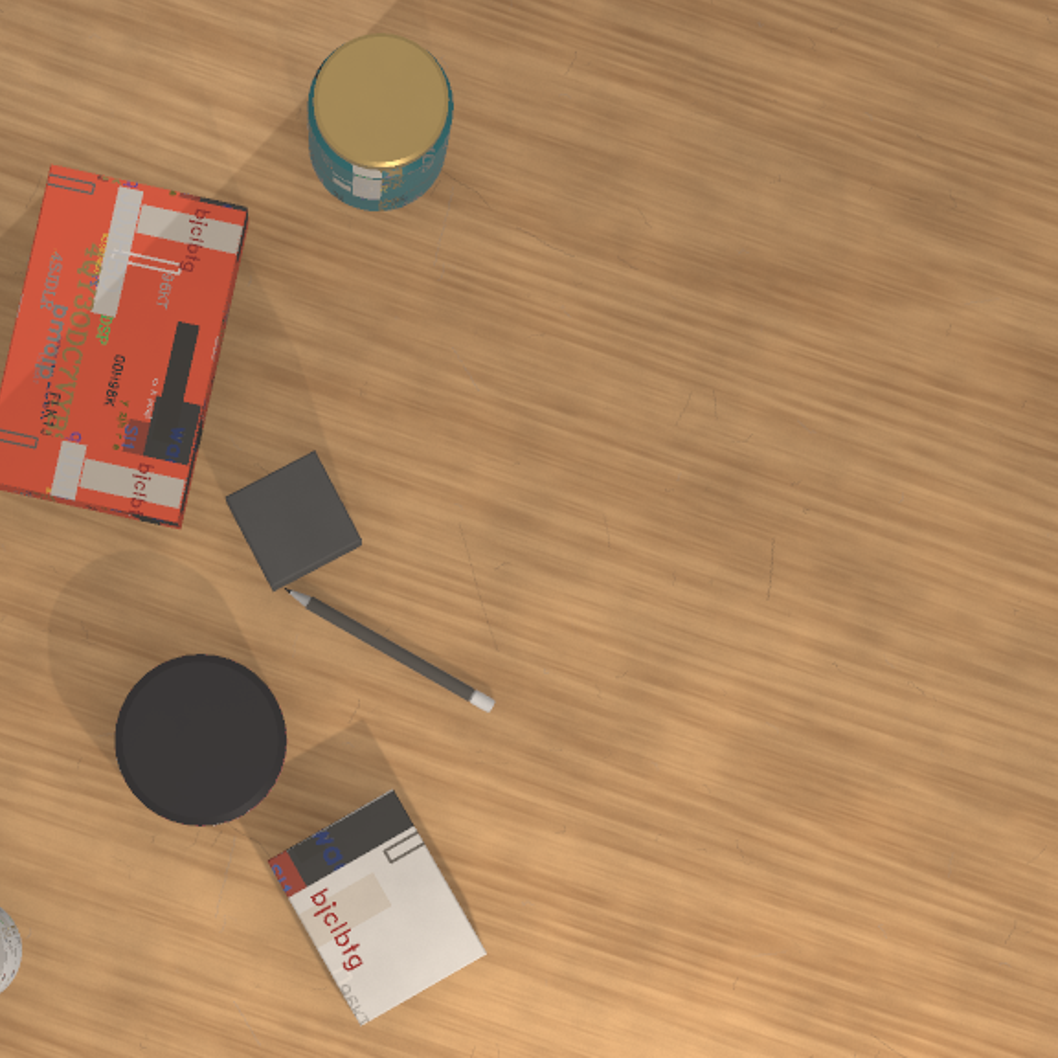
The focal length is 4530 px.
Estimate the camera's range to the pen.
Approx. 2.26 m.
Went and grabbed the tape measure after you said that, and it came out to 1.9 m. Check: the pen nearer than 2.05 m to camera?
Yep.
